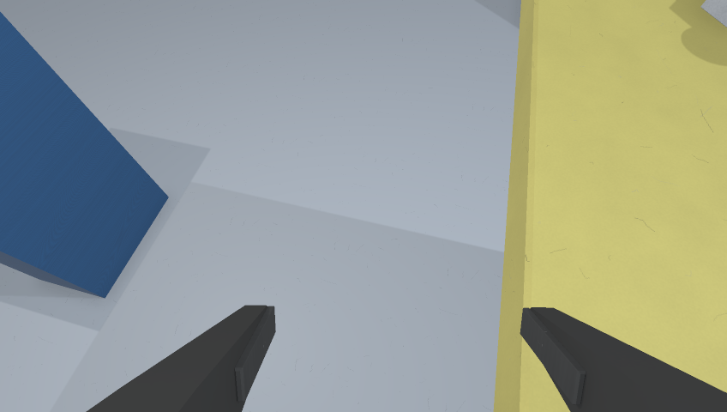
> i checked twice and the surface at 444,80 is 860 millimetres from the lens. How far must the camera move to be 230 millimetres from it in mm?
630 millimetres.
